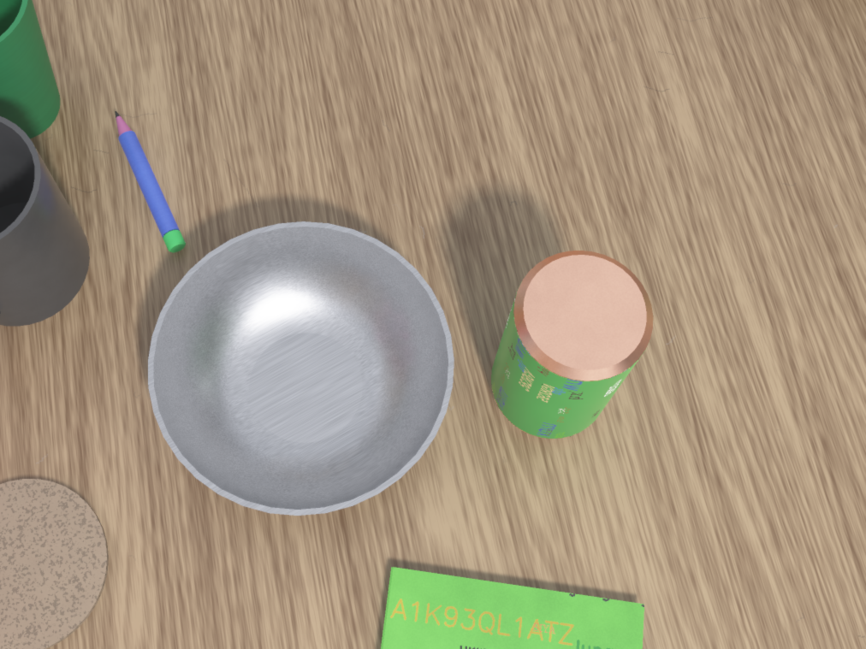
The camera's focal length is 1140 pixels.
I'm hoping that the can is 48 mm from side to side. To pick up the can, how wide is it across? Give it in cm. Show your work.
Distance from the camera ~ 54.3 cm
Edge pixels: (512, 305), (621, 382)
Size in pixels = sqrt((621 - 512)**2 + (382 - 305)**2) = 133 px
Physical size = distance from the camera * size in pixels / focal length = 54.3 * 133 / 1140 = 6.3 cm
